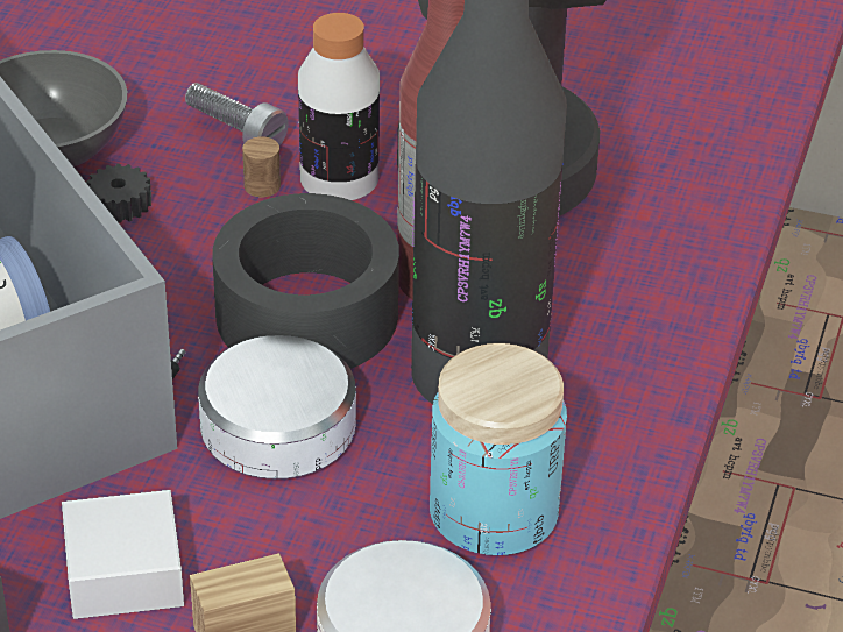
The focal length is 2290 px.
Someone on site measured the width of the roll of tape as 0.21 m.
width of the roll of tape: 0.21 m
